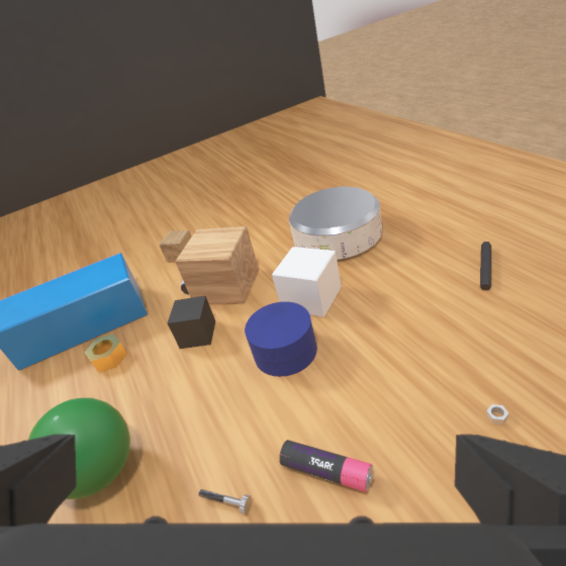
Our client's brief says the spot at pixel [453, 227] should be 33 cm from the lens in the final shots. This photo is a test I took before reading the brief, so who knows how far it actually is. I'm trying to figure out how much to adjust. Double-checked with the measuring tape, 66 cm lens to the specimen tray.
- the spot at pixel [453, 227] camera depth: 41 cm
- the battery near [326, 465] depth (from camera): 24 cm
